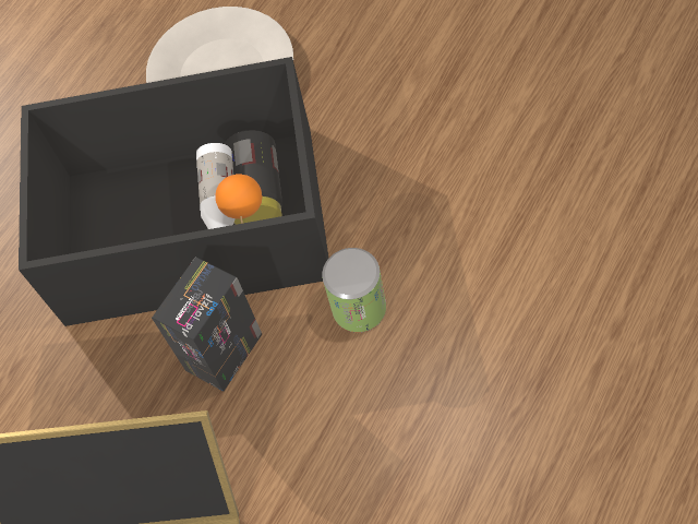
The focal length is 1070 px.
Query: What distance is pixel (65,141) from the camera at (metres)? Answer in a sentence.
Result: It's about 1.53 m away.
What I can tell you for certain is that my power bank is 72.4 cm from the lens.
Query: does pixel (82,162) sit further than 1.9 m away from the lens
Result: no
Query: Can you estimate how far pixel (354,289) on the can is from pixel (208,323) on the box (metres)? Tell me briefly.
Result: Roughly 0.19 m in a straight line.
